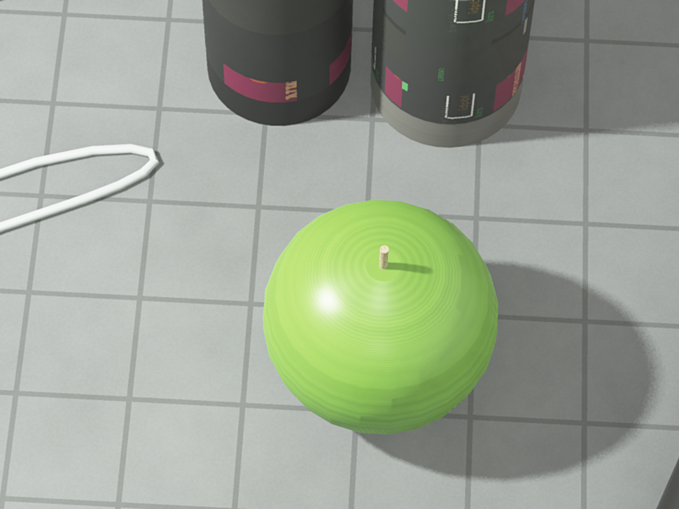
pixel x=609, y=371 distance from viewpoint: 30.3 in.
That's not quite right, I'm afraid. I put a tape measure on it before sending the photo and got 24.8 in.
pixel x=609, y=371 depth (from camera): 24.8 in.
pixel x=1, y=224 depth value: 25.4 in.
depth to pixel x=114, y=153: 25.9 in.
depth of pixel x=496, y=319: 23.7 in.
